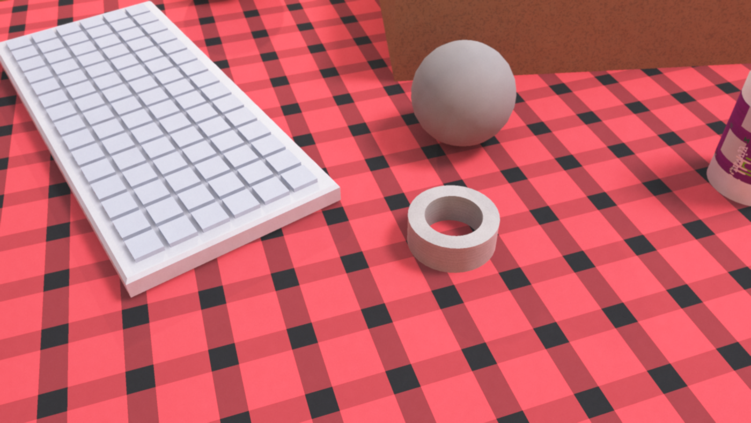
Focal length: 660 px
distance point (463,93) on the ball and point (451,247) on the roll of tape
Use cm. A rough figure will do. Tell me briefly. roughly 10 cm
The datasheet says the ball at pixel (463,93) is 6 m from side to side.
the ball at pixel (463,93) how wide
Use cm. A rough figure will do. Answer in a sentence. 6 m can't be right. It looks like about 6 cm.
